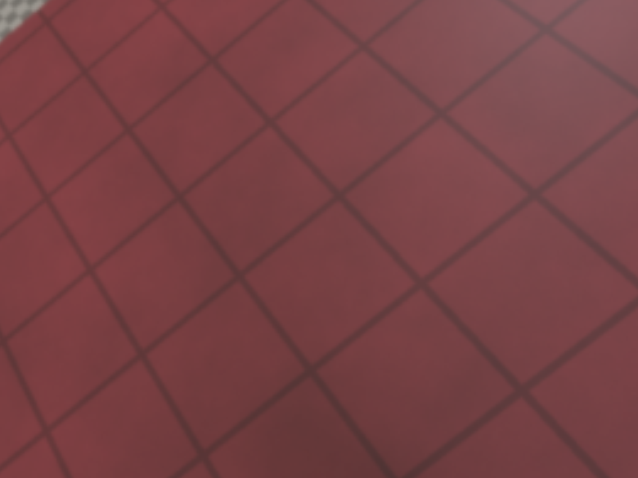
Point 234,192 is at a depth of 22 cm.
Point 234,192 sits 22 cm from the camera.
